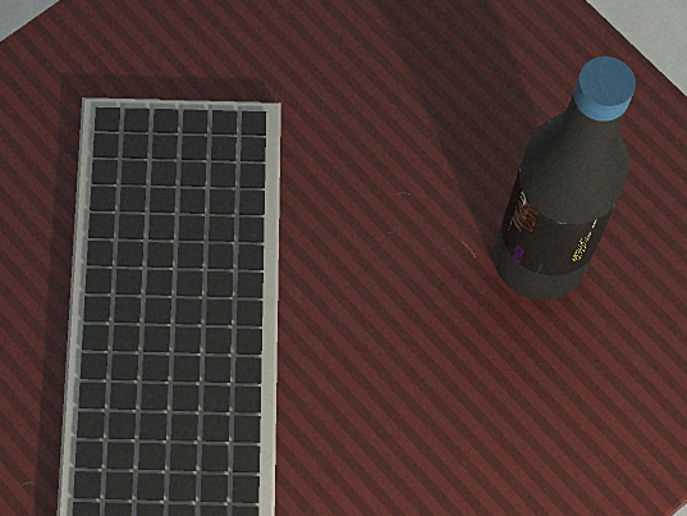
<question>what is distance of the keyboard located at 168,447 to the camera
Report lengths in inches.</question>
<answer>47 inches.</answer>
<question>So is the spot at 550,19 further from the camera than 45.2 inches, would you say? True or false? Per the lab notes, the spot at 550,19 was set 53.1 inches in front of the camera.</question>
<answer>True.</answer>
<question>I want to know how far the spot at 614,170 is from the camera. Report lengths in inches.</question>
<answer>44.4 inches.</answer>
